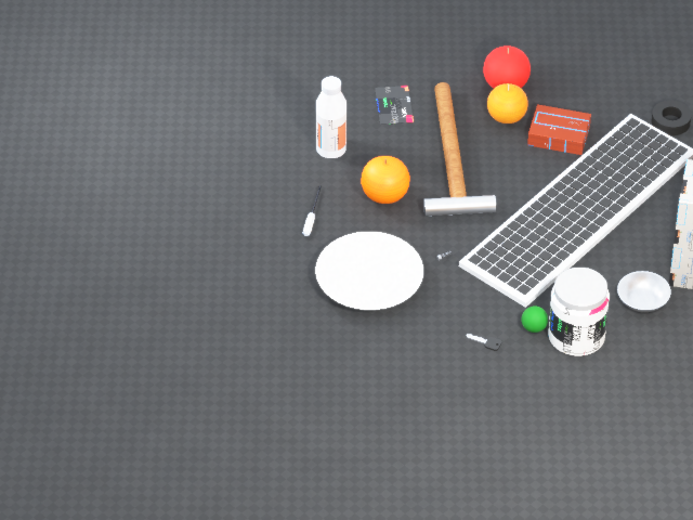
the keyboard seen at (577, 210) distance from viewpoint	4.67 m
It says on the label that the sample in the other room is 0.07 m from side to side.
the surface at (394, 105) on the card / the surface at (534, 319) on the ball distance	0.54 m
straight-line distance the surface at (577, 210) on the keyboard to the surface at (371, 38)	0.52 m
